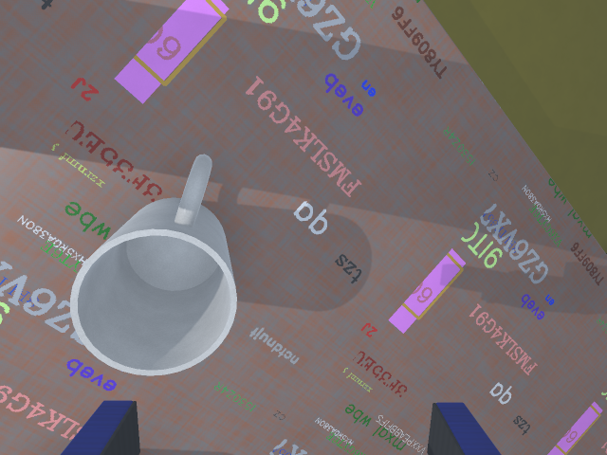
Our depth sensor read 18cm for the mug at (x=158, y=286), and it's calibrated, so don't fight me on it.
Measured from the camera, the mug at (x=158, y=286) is 18cm away.
